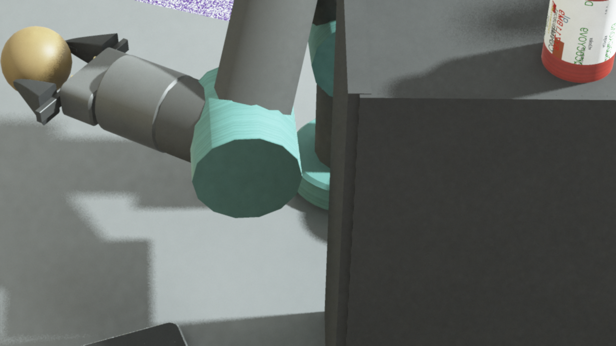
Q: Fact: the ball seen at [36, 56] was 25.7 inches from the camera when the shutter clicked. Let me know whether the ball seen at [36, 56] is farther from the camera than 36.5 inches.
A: no
